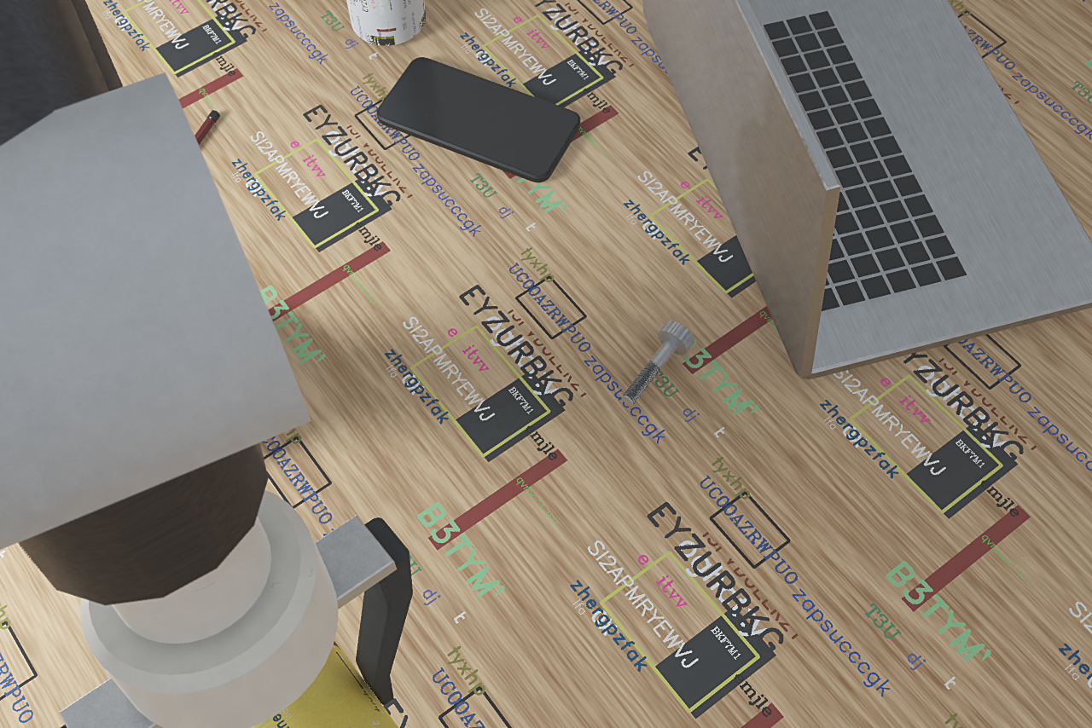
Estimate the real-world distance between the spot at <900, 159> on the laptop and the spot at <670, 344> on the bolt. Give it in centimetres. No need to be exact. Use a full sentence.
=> Measured point to point, the spot at <900, 159> on the laptop and the spot at <670, 344> on the bolt are 24 centimeters apart.
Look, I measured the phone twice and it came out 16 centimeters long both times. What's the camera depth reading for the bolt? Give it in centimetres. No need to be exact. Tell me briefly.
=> The bolt sits 95 centimeters from the camera.
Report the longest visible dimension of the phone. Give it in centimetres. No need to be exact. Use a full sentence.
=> The span of the phone along its longest direction is 16 centimeters.
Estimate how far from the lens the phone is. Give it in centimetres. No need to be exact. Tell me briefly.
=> The camera is separated from the phone by 107 centimeters.
